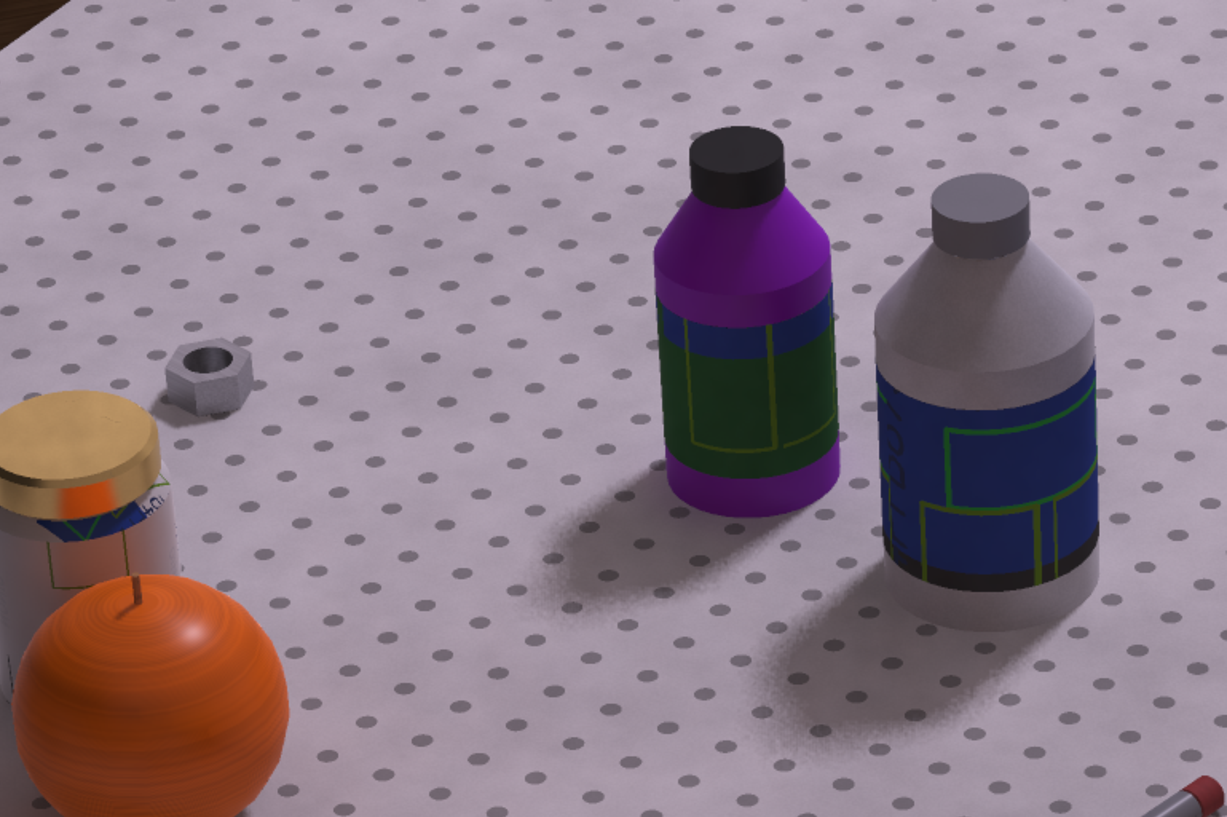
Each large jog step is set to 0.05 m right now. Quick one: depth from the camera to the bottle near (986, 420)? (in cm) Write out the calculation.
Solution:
Actual size: about 6.7 cm
Edges: (878, 406), (1095, 399)
Size in pixels = sqrt((1095 - 878)^2 + (406 - 399)^2) = 217 px
Focal length: about 6800 px
Depth = focal length * actual size / size in pixels = 6800 * 6.7 / 217 = 210.0 cm
